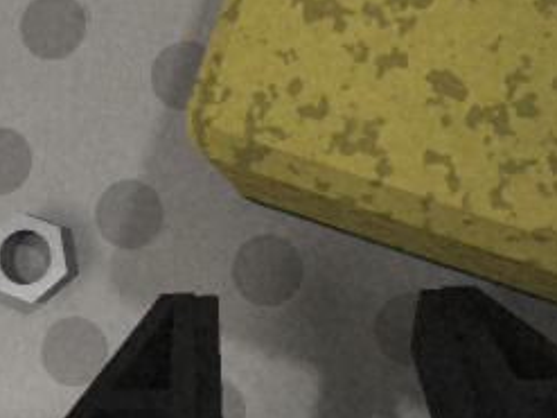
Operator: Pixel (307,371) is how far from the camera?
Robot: I'd say 98 mm.
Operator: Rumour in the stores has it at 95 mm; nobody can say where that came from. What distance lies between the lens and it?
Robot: Maybe 98 mm.
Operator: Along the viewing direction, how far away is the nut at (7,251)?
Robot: I'd estimate 99 mm.
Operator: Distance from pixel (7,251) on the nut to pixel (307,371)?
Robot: 39 mm or so.
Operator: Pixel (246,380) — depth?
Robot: It's roughly 99 mm from the lens.
